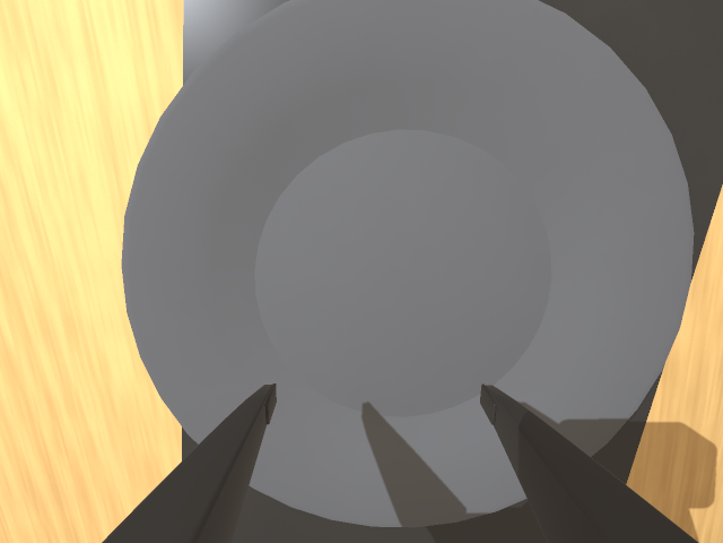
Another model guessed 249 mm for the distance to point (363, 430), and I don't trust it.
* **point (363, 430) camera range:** 218 mm.
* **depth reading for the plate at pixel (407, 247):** 197 mm.
